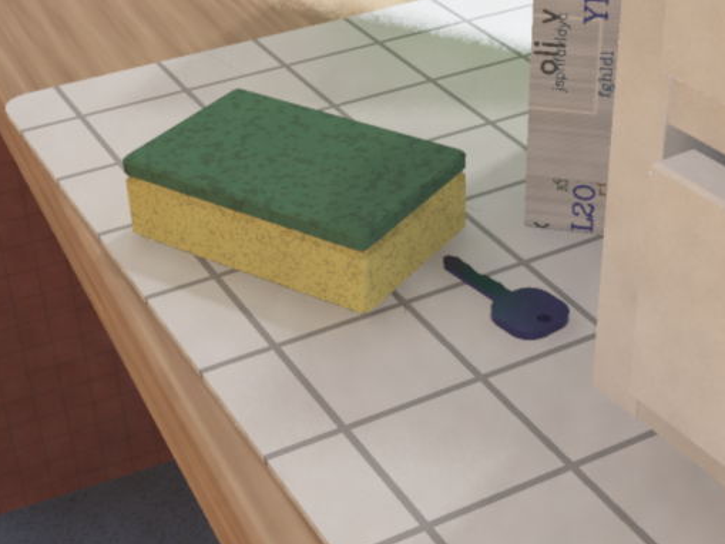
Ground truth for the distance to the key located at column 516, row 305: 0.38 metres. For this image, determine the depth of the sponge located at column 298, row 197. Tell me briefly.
0.385 metres.
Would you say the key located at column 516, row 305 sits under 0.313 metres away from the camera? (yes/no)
No.
